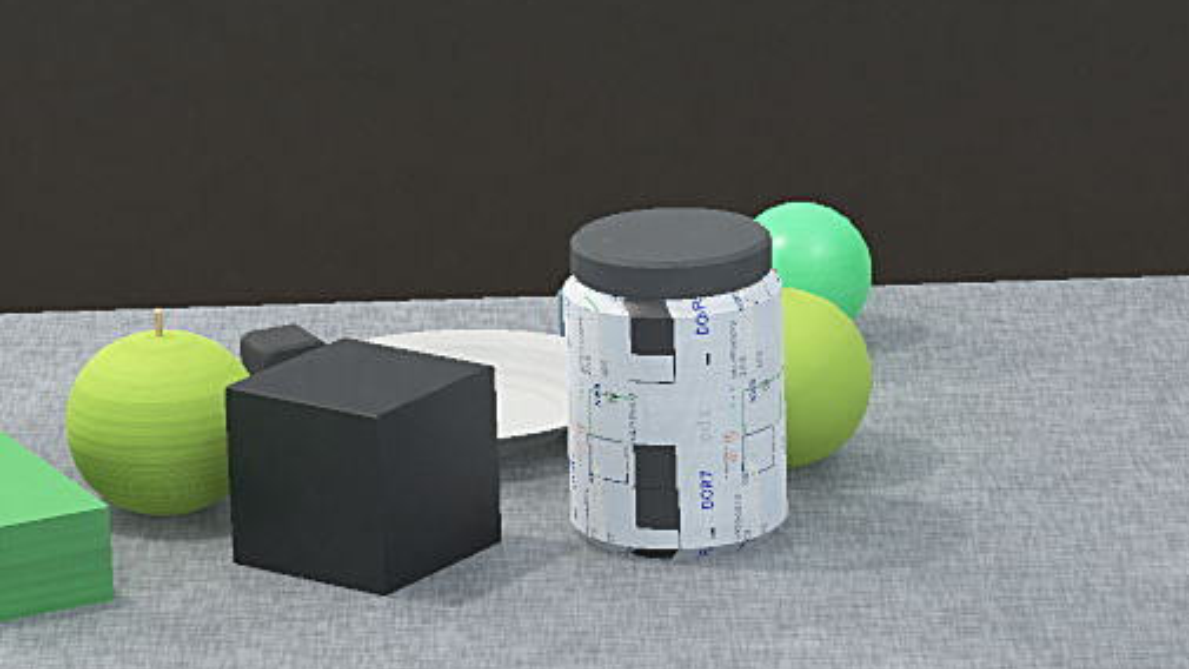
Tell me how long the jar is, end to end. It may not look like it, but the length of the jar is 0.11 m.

0.11 m.

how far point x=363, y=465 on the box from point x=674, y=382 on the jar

0.1 m.

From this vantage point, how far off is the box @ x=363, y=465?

1.88 m.

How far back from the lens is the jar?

1.89 m.

